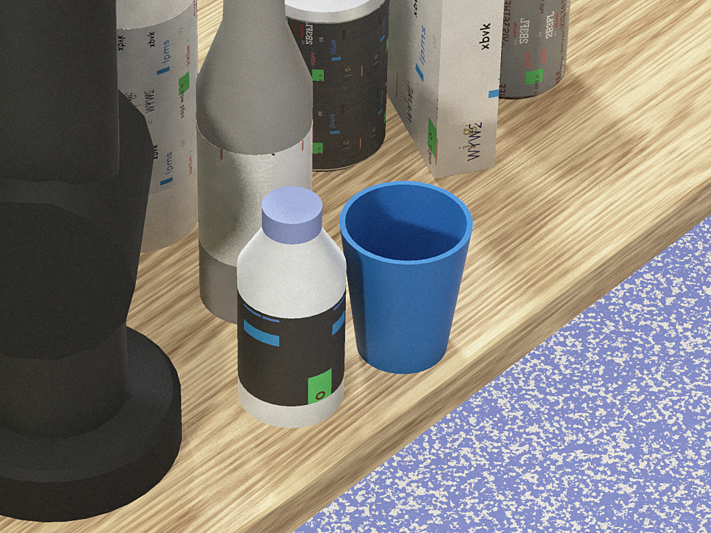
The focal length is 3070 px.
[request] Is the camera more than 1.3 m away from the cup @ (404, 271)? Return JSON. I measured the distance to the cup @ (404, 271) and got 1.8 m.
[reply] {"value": true}
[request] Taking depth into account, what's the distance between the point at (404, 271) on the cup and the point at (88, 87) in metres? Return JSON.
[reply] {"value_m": 0.3}
